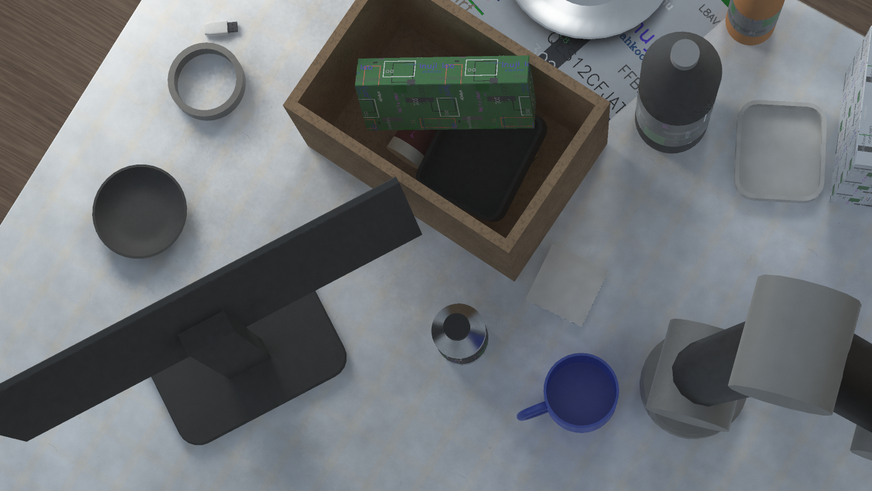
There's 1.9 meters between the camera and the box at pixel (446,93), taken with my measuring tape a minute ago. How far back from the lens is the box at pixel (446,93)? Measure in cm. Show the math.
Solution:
Depth = 190.0 cm, as given
No estimate is needed, so the answer is 190.0 cm.
